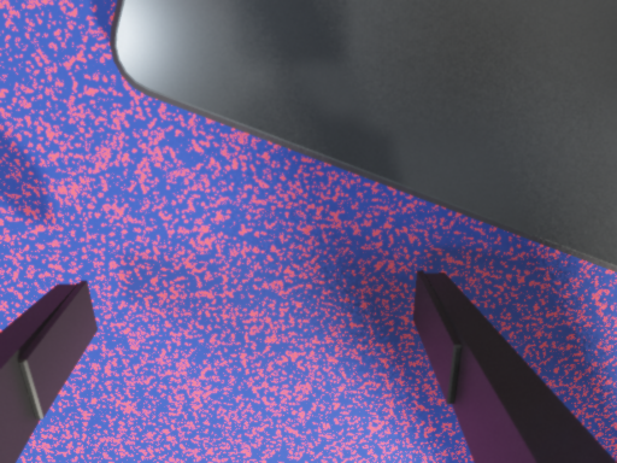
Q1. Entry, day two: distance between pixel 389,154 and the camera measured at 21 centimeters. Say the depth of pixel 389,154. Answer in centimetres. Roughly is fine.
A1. 21 centimeters

